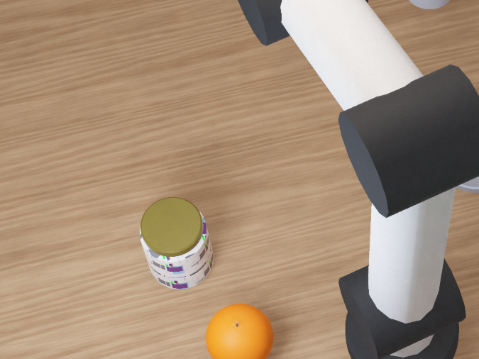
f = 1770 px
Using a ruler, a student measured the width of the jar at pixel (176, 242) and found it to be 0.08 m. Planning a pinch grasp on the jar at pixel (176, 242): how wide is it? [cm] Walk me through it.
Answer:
Actual size ≈ 8.0 cm (your figure)
So the width is 8.0 cm.
